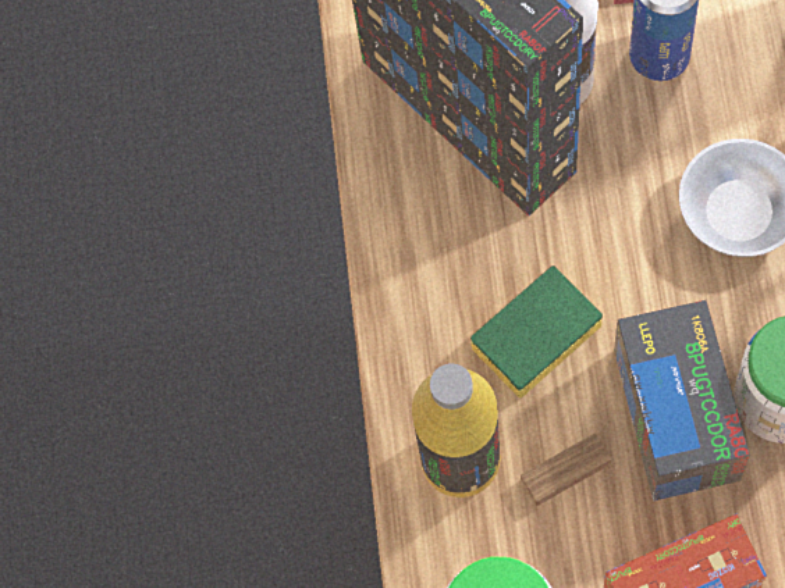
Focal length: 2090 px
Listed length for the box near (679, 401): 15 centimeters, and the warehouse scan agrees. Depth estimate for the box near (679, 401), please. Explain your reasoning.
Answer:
True size = 15.0 cm (as stated)
Endpoints: (657, 310), (703, 487)
Size in pixels = √((703 - 657)² + (487 - 310)²) = 183 px
Distance from the camera = focal length · true size / size in pixels = 2090 · 15.0 / 183 = 171.3 cm
